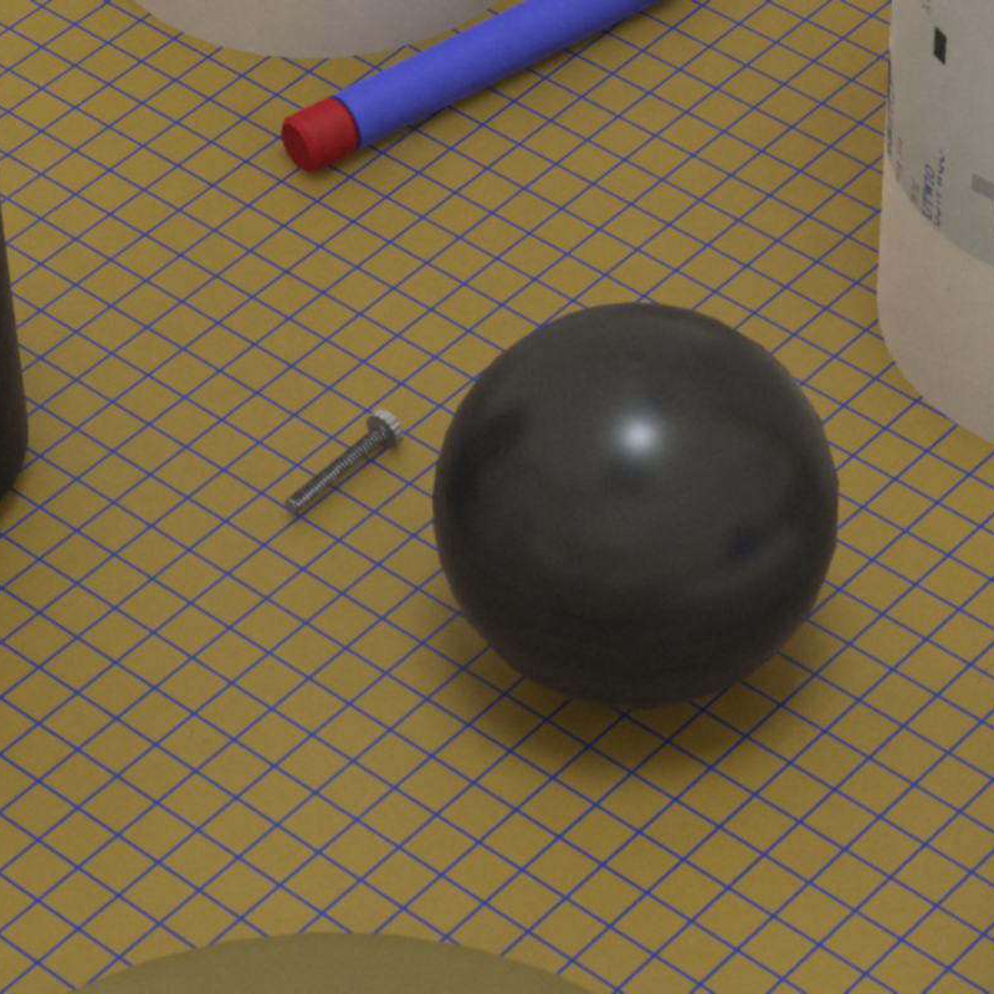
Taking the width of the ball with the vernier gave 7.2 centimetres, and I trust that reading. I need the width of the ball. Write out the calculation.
Physical size = 7.2 cm (your figure)
There's nothing to calculate: the width is 7.2 cm.
